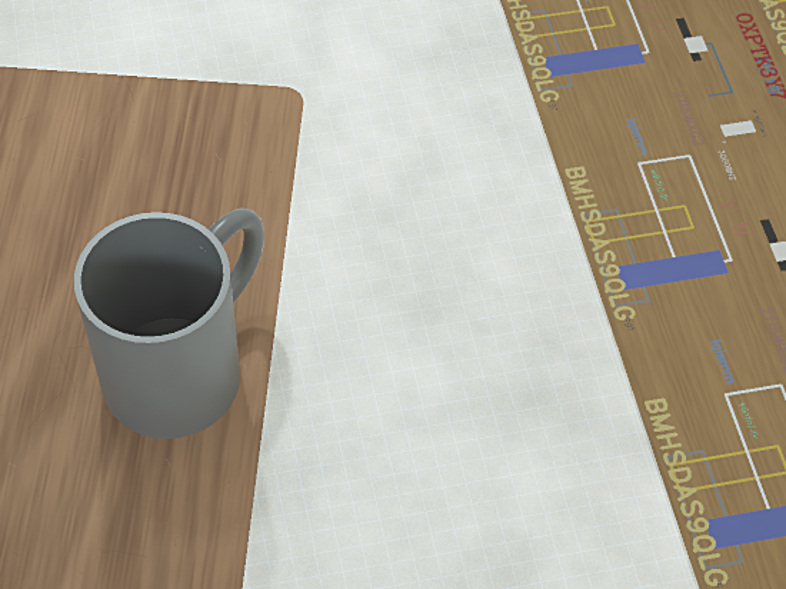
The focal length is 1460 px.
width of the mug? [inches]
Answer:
2.7in
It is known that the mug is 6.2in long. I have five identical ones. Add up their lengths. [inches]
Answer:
31in
